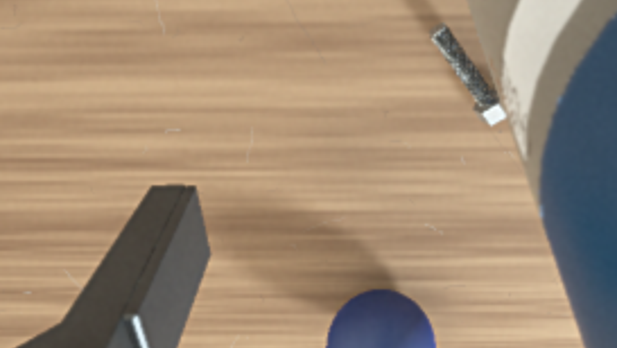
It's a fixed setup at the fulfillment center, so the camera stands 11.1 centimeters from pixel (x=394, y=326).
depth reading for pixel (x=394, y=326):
11.1 centimeters
